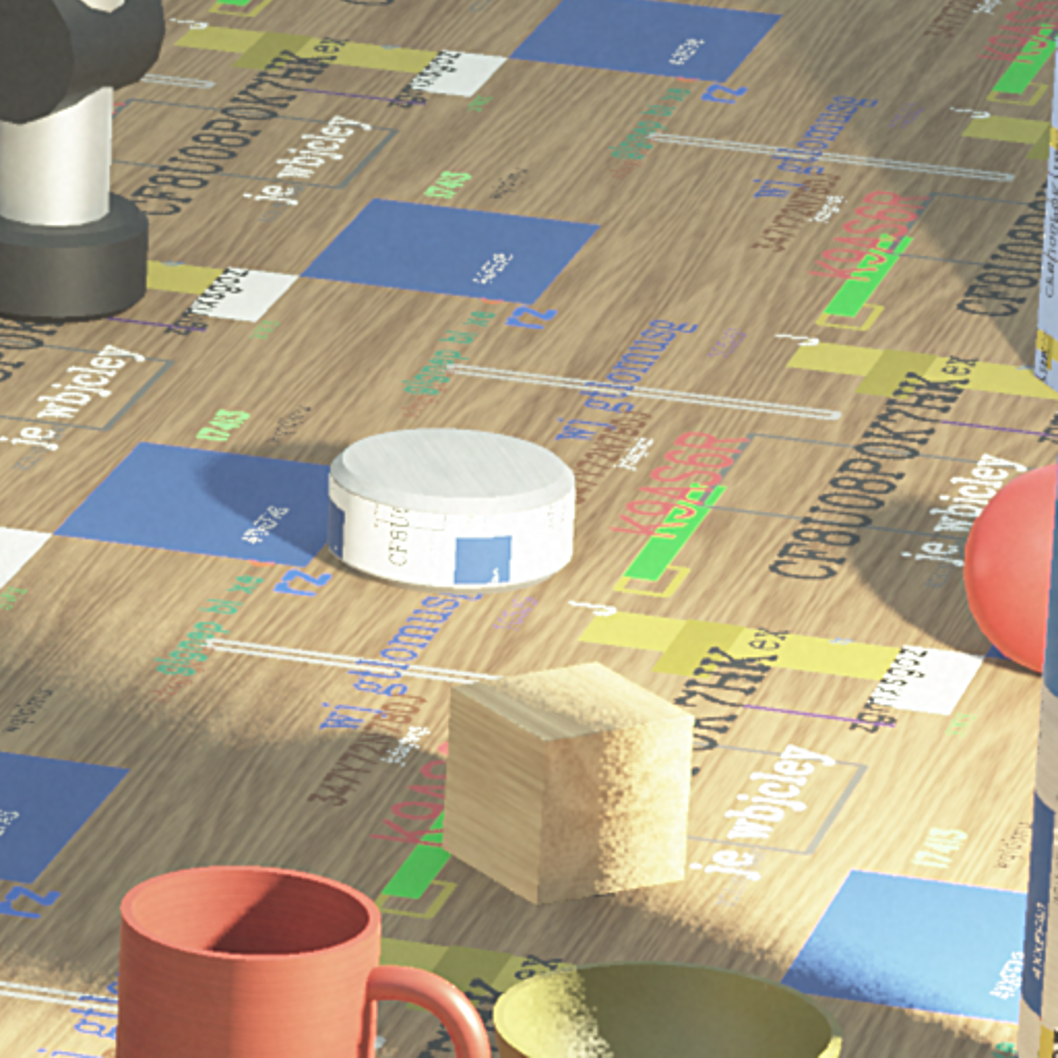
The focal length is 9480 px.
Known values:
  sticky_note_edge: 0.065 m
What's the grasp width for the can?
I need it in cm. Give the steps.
Depth ≈ 327.8 cm
Edges: (330, 505), (572, 518)
Span in the image = √((572 - 330)² + (518 - 505)²) = 242 px
Actual span = depth × span in the image / focal length = 327.8 × 242 / 9480 = 8.4 cm
